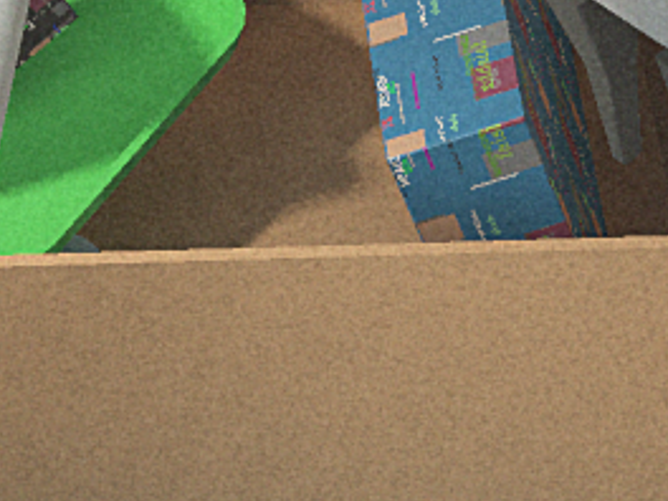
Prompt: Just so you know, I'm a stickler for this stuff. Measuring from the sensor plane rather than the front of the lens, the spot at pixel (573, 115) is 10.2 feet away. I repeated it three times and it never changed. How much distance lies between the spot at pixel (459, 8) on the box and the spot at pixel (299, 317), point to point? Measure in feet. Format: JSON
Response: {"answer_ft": 0.6}

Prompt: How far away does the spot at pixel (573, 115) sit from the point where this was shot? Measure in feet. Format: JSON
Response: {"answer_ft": 10.2}

